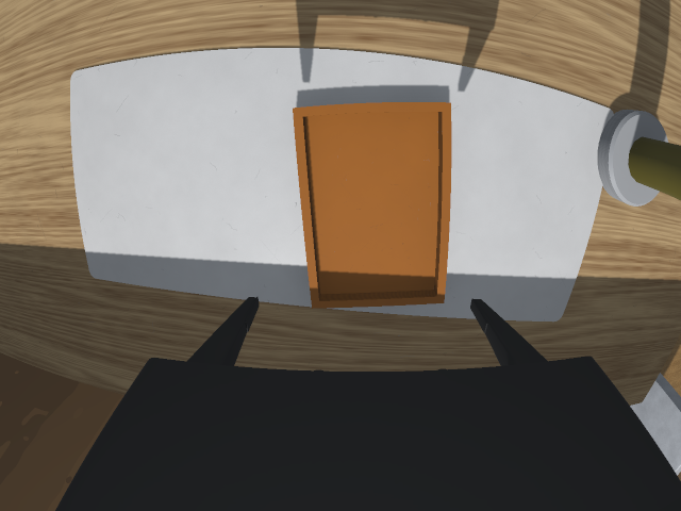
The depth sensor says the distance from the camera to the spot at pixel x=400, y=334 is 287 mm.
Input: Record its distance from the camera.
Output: 287 mm
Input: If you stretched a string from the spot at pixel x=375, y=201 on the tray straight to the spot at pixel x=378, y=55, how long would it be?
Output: approx. 101 mm
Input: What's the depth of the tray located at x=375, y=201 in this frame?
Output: approx. 239 mm
